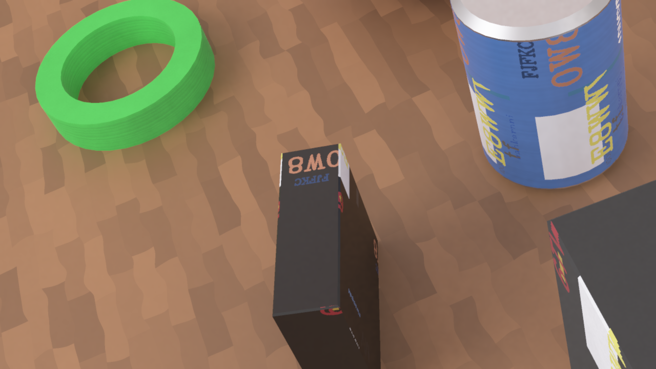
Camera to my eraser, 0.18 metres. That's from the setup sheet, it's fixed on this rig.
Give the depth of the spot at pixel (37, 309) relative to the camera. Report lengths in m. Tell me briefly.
The range from the camera to the spot at pixel (37, 309) is 0.548 metres.
